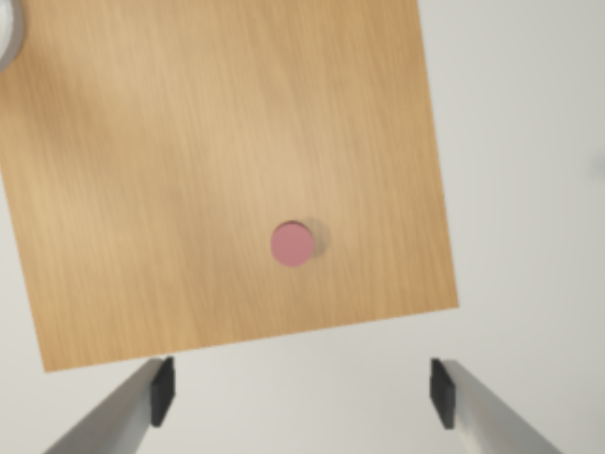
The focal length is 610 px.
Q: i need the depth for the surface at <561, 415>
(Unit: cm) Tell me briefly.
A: That's 47.9 cm.
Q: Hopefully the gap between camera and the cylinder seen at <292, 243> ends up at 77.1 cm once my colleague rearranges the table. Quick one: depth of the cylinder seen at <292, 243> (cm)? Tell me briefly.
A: Roughly 43.4 cm.
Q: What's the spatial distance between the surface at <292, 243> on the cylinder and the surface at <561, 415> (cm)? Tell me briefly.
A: It's about 25.1 cm.
